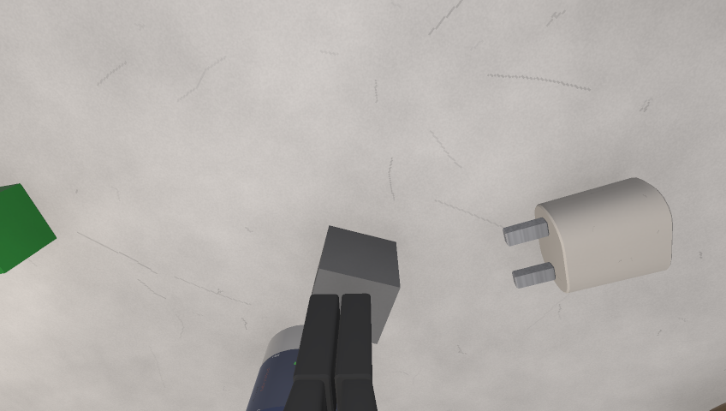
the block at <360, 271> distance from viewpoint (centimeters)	13
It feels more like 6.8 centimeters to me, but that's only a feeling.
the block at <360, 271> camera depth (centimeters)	13
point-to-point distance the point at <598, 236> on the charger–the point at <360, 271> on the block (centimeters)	8.3
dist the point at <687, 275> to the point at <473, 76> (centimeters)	13.6
